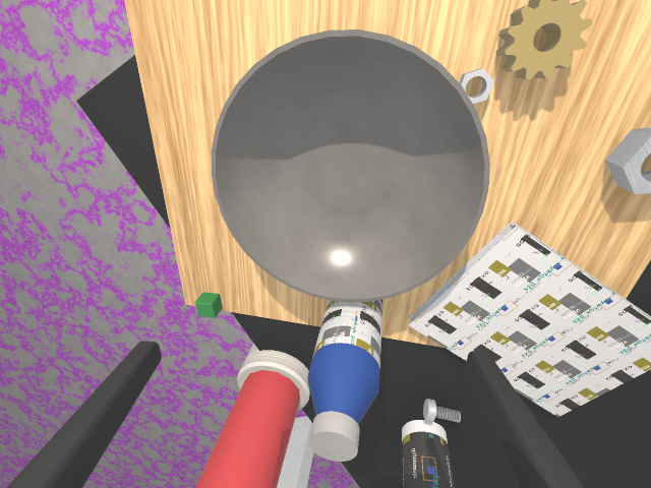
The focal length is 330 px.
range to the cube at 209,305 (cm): 33.9
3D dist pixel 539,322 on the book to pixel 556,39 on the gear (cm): 22
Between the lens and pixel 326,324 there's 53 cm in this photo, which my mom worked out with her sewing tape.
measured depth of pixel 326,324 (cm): 53
